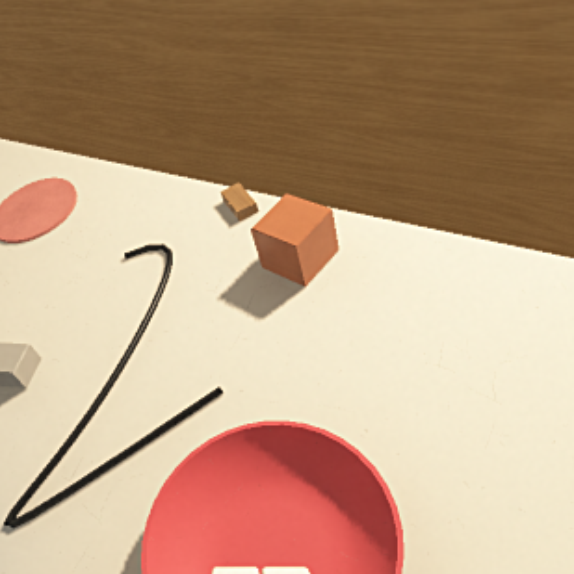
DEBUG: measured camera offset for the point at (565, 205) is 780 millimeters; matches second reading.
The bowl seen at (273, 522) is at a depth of 351 millimeters.
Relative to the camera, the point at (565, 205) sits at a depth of 780 millimeters.
